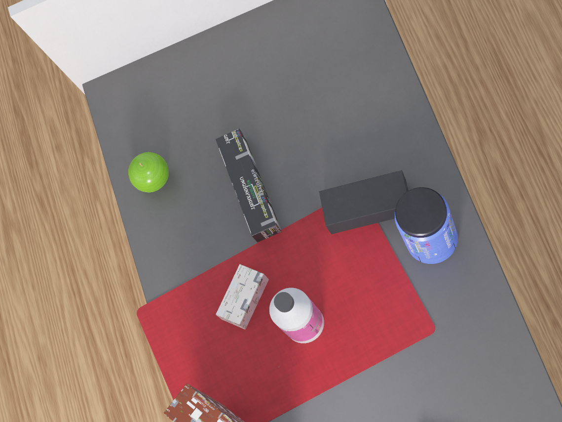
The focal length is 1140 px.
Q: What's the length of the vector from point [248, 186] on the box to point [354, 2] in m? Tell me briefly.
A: They're about 0.41 m apart.
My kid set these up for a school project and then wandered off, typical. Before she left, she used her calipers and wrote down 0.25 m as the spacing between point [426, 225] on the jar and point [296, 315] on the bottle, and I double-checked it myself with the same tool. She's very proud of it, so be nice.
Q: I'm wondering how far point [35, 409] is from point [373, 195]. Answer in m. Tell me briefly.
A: Straight line: 1.42 m.
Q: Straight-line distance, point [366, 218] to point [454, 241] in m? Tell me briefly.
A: Straight line: 0.15 m.
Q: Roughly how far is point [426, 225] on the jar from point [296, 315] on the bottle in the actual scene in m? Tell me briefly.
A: 0.25 m, as you mentioned.
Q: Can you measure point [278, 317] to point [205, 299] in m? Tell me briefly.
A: It comes to 0.21 m.
